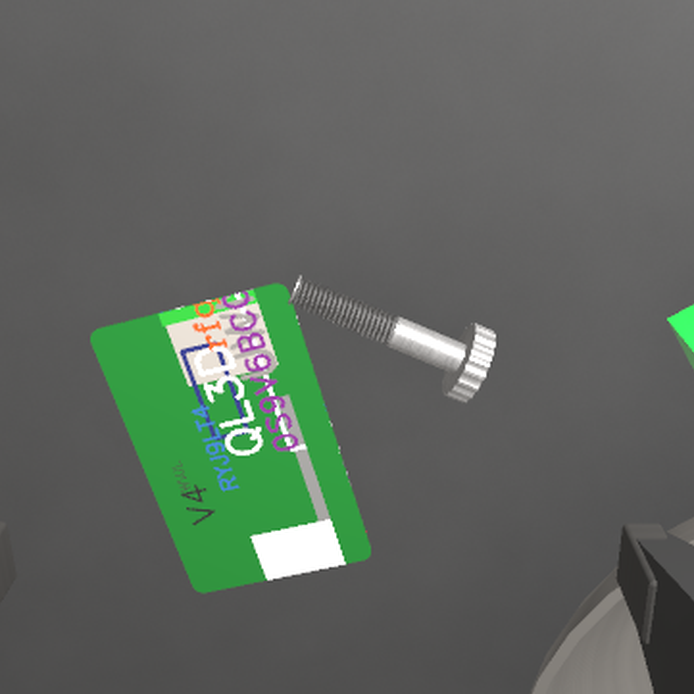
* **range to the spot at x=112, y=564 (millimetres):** 256
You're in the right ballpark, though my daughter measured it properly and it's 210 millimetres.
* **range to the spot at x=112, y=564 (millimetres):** 210
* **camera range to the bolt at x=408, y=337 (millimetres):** 172
